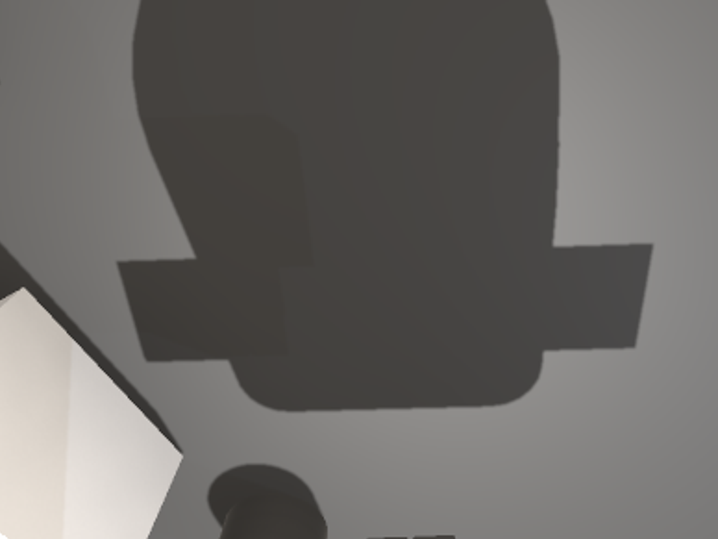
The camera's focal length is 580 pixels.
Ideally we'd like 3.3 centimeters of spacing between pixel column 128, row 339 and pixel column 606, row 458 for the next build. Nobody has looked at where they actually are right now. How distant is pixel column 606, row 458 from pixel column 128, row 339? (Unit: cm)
11.7 centimetres

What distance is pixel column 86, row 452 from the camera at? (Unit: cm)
12.2 centimetres

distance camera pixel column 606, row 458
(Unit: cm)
14.1 centimetres

